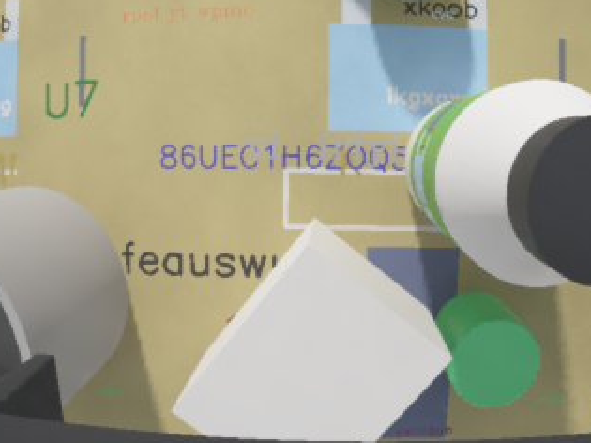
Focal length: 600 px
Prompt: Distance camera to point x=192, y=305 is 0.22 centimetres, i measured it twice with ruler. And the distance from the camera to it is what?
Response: Roughly 21.3 centimetres. The 0.22 centimetres figure must have the wrong number or unit.

